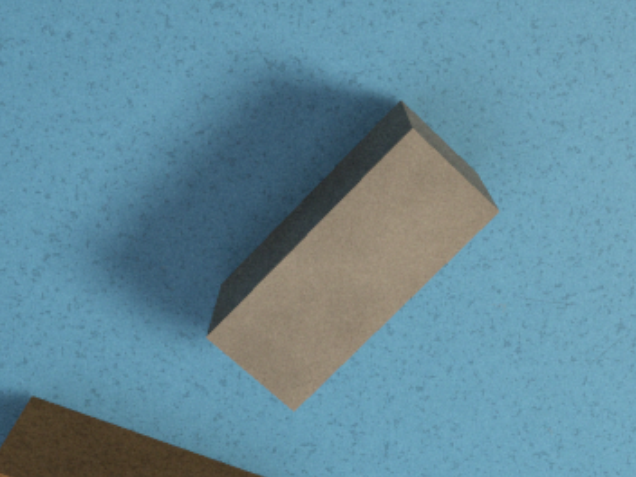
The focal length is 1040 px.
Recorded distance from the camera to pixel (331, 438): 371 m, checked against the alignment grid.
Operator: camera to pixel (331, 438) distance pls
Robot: That 371 m doesn't fit this picture. I'd estimate 371 mm.
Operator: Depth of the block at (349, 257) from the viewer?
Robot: 302 mm
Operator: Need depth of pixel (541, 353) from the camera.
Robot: 361 mm
